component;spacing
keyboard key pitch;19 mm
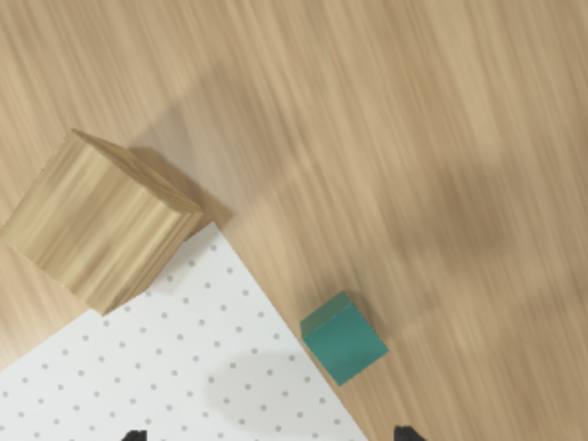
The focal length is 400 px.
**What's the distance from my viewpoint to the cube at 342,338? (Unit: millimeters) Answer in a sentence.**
The cube at 342,338 sits about 195 mm away.

